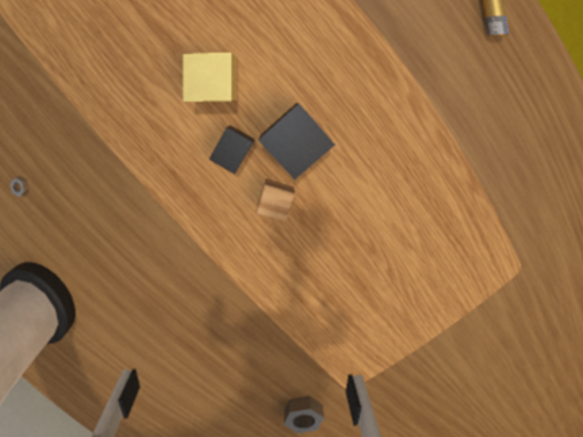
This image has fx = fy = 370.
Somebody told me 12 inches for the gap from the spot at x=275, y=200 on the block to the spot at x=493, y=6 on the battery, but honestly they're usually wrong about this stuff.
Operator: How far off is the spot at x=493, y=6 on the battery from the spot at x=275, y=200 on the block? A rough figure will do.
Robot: 9 inches
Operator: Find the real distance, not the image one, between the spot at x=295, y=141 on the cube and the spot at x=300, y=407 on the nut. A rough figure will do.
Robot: 11 inches
